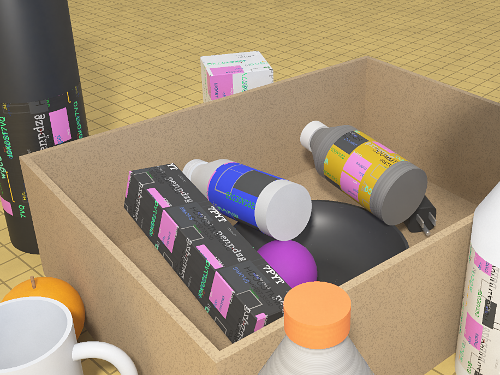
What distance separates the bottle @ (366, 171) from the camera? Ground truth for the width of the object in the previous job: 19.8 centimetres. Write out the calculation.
Actual size ≈ 5.5 cm
Endpoints: (344, 193), (378, 142)
Size in the image = √((378 - 344)² + (193 - 142)²) = 61 px
Focal length ≈ 670 px
Distance = focal length · actual size / size in the image = 670 · 5.5 / 61 = 60.4 cm
